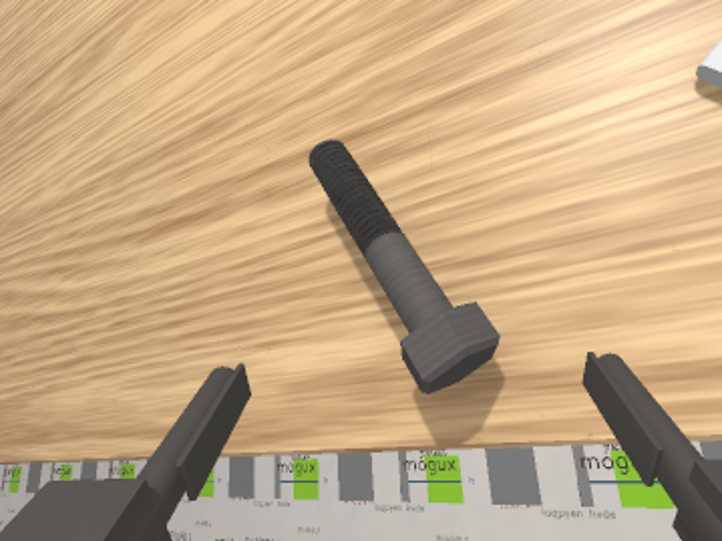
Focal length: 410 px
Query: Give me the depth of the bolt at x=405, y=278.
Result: 15.1cm
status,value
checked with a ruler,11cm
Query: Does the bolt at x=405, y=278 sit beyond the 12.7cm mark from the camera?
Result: No
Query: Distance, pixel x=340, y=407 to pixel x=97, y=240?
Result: 18.8cm
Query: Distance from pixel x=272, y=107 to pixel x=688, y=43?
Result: 15.3cm
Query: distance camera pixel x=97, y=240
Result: 24.7cm
